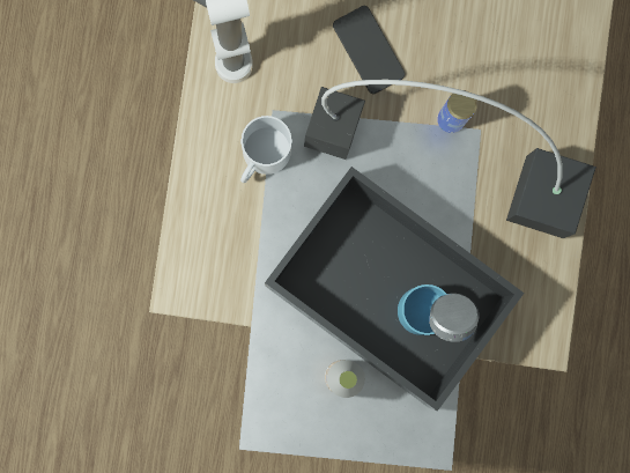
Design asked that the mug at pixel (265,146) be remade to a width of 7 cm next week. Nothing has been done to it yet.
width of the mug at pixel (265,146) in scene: 9 cm
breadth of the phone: 8 cm
